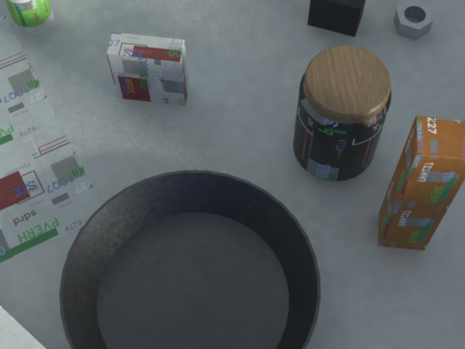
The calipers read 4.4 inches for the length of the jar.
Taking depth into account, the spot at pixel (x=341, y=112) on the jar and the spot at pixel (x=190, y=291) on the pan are 6.9 inches apart.
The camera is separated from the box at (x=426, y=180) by 19.2 inches.
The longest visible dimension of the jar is 4.4 inches.
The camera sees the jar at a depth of 20.8 inches.
